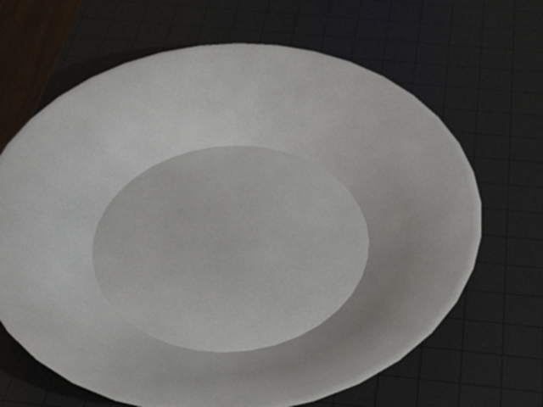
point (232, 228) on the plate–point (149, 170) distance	4.5cm
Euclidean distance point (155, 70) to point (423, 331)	16.5cm
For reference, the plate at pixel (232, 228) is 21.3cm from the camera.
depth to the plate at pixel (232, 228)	21.3cm
